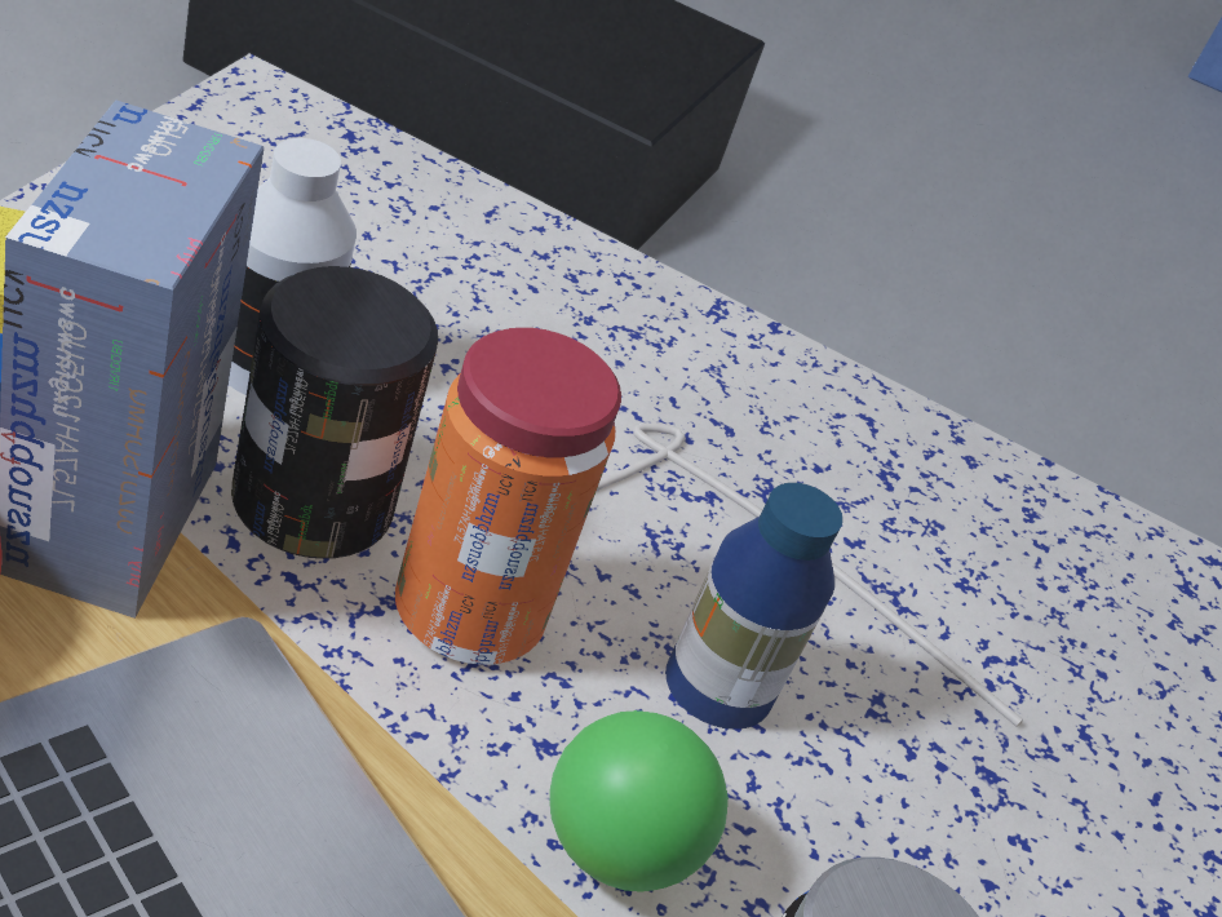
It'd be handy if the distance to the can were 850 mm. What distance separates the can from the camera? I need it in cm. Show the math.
Physical span ≈ 12.6 cm
Endpoints: (292, 553), (363, 270)
Span in pixels = √((363 - 292)² + (553 - 270)²) = 292 px
Focal length ≈ 1680 px
Depth = focal length · physical span / span in pixels = 1680 · 12.6 / 292 = 72.5 cm
